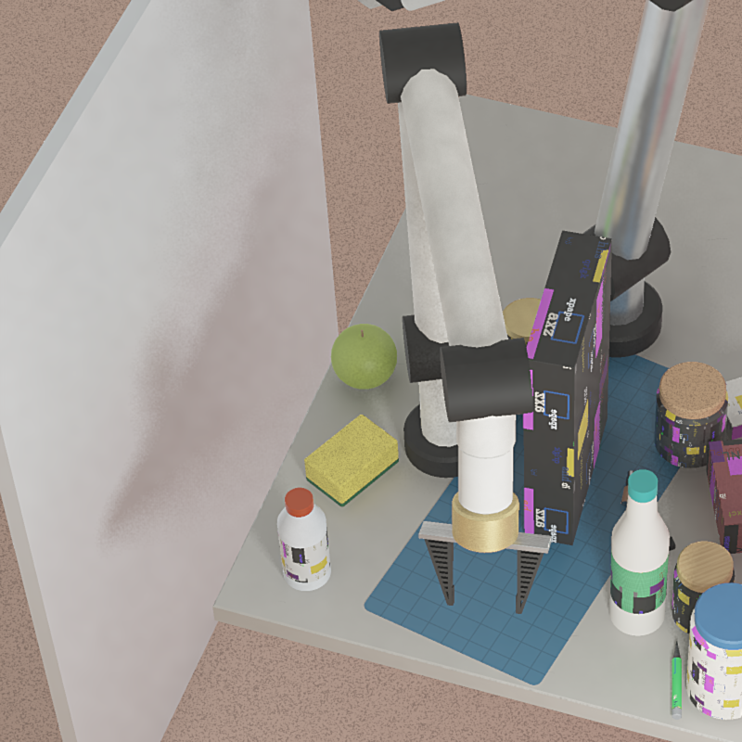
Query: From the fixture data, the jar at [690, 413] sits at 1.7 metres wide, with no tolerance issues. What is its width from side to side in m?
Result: 1.7 metres can't be right. It looks like about 0.08 metres.
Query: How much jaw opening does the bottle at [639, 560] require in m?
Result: Just about 0.06 metres.
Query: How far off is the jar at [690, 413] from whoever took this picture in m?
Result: 3 metres.
